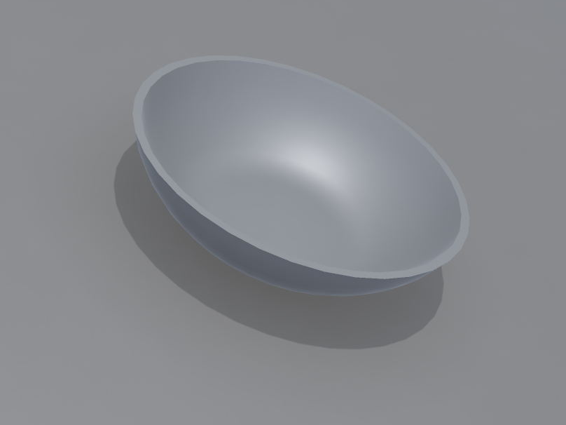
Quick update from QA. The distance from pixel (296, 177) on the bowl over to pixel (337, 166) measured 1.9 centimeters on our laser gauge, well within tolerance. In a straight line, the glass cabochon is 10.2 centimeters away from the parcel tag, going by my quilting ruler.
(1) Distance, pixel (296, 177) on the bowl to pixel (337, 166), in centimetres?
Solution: 1.9 centimeters
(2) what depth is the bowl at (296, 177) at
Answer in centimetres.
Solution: 65.7 centimeters
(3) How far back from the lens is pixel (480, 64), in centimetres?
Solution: 83 centimeters
